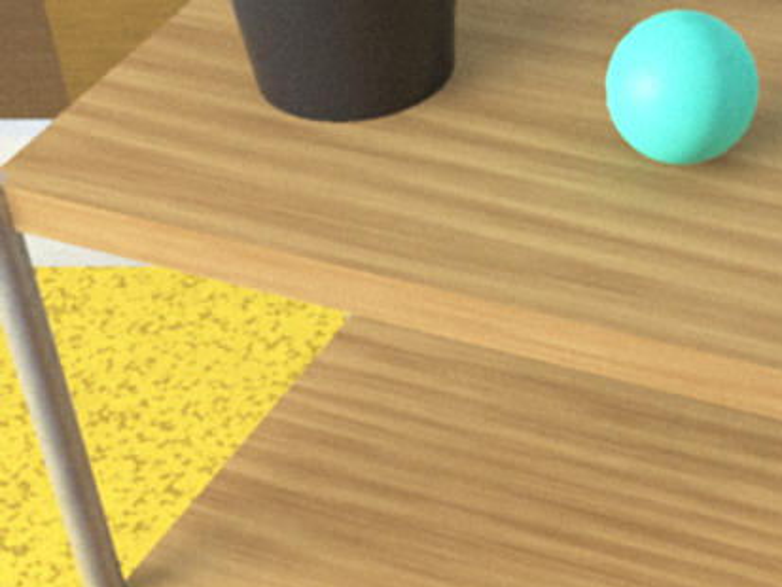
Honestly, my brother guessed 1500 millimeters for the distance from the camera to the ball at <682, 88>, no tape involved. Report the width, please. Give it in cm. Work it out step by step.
Distance from the camera ≈ 52.6 cm
Edges: (629, 140), (736, 33)
Apparent size = √((736 - 629)² + (140 - 33)²) = 151 px
Focal length ≈ 2040 px
Actual size = distance from the camera · apparent size / focal length = 52.6 · 151 / 2040 = 3.9 cm
